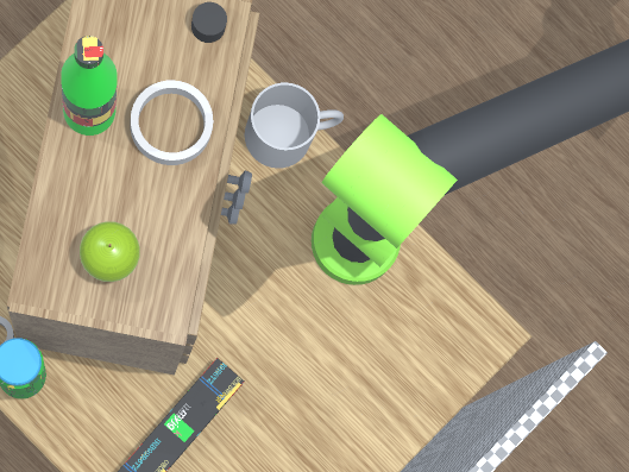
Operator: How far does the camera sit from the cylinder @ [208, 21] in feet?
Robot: 6.7 ft.
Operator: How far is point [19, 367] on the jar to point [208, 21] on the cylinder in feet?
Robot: 1.5 ft.
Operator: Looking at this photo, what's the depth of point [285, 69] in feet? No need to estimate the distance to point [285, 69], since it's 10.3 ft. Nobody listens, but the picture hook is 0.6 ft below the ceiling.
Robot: 10.3 ft.
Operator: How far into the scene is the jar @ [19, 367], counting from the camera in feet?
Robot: 6.8 ft.
